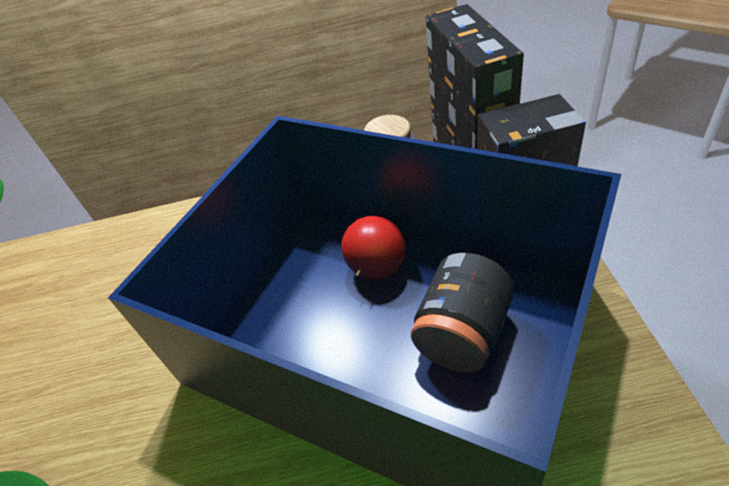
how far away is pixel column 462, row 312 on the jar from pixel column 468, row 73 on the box 28.2 cm
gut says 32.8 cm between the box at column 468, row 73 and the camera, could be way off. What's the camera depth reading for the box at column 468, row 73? 60.9 cm
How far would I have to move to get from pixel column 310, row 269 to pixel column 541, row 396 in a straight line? 32.5 cm
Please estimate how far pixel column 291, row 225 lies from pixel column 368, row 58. 51 cm
